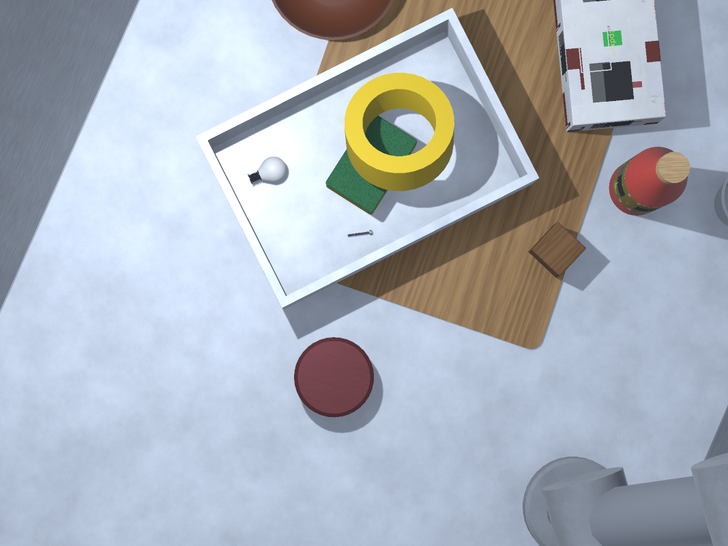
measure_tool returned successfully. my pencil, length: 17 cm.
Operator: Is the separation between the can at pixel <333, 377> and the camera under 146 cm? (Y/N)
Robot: N.
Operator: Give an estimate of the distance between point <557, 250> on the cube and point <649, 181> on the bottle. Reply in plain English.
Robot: Just about 16 cm.
